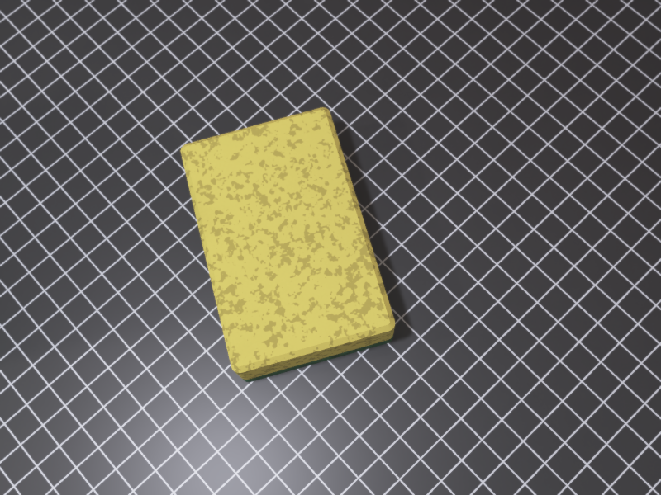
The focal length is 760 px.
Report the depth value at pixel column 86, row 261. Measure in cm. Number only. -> 32.2
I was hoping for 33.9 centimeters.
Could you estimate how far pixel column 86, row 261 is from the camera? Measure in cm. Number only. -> 32.2
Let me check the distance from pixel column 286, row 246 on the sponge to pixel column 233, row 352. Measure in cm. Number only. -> 4.5
